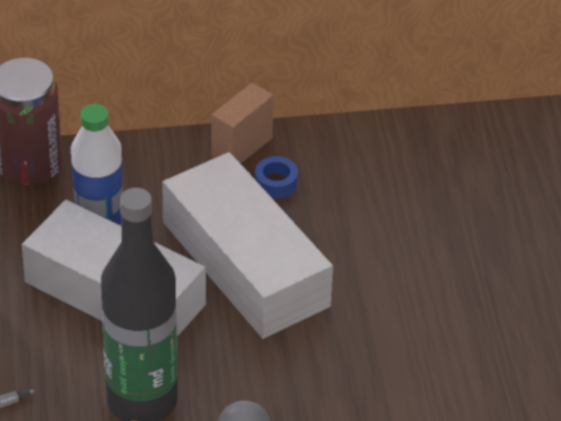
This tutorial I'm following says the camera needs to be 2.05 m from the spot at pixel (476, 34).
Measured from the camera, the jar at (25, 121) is 2.56 m away.
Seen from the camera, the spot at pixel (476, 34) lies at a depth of 3.13 m.
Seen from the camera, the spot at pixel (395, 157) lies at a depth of 2.68 m.
